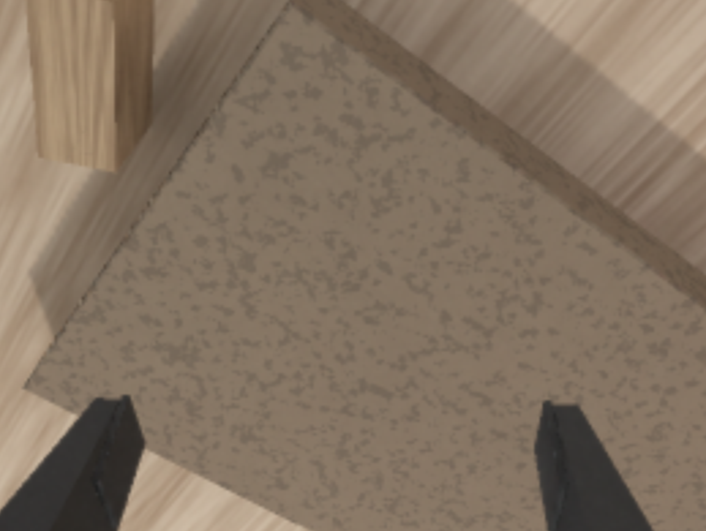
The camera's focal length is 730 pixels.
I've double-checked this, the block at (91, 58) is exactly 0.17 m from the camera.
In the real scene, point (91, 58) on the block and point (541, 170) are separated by 0.11 m, point to point.
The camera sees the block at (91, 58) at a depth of 0.17 m.
